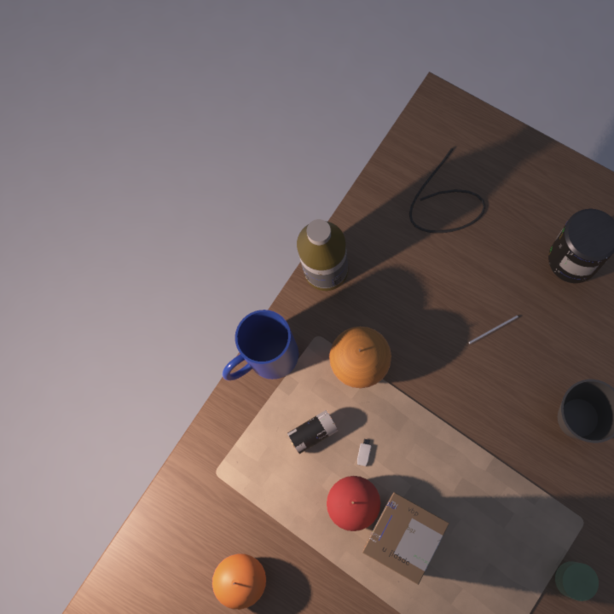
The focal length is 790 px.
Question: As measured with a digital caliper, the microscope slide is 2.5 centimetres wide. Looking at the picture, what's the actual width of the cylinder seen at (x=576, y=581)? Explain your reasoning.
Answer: Distance ≈ 99.7 cm
Edge pixels: (556, 574), (597, 587)
Apparent size = √((597 − 556)² + (587 − 574)²) = 43 px
Real size = distance × apparent size / focal length = 99.7 × 43 / 790 = 5.4 cm
